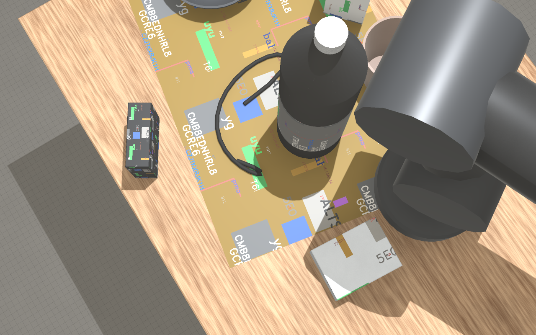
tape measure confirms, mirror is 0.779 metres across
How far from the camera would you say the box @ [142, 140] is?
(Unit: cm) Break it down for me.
Actual size ≈ 9.8 cm
Edges: (141, 177), (143, 102)
Size in pixels = √((143 - 141)² + (177 - 102)²) = 75 px
Focal length ≈ 680 px
Distance = focal length · actual size / size in pixels = 680 · 9.8 / 75 = 88.9 cm
